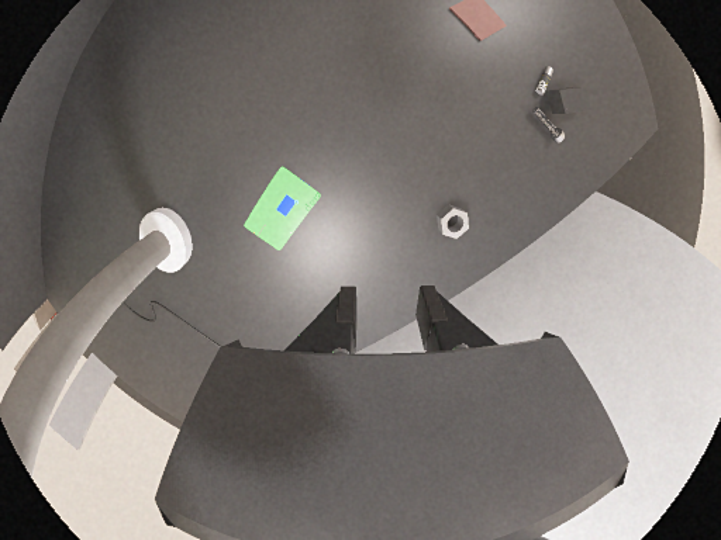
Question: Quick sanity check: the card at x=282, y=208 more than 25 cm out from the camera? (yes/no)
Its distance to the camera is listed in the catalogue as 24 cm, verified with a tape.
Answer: no

